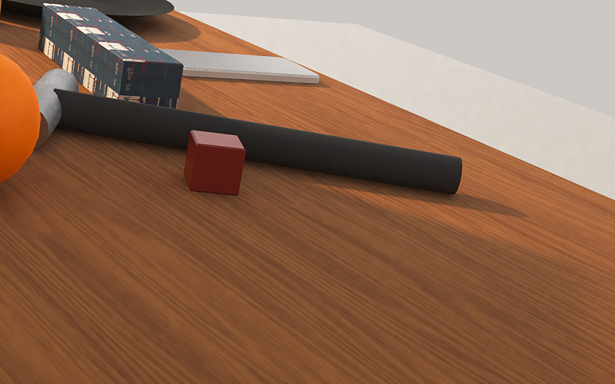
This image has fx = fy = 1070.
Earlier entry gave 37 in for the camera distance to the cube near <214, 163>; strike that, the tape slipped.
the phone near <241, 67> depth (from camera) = 37 in
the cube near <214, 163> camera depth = 24 in
